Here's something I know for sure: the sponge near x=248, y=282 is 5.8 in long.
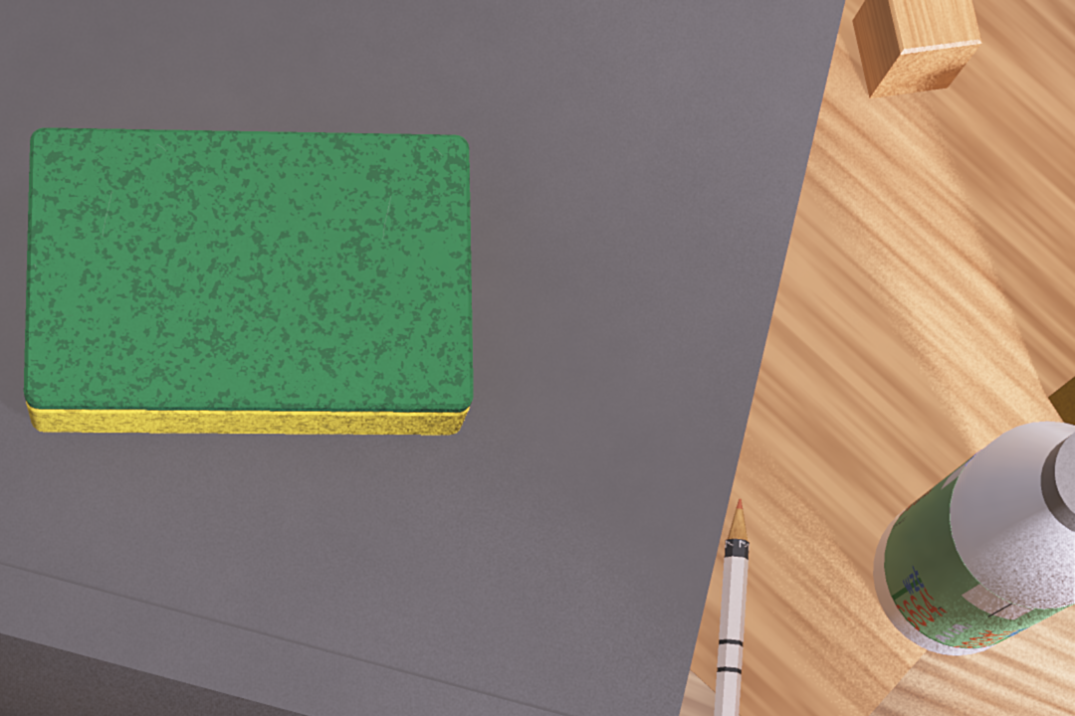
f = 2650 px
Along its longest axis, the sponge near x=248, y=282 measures 5.8 in.
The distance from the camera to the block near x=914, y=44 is 48 in.
